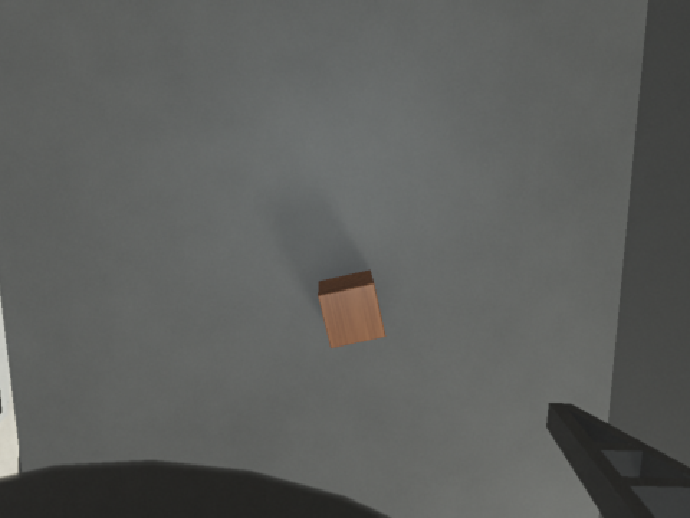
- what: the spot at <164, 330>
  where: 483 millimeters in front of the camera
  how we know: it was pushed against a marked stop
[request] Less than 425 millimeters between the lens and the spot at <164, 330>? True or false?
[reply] false
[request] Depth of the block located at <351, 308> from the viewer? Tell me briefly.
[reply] 443 millimeters.
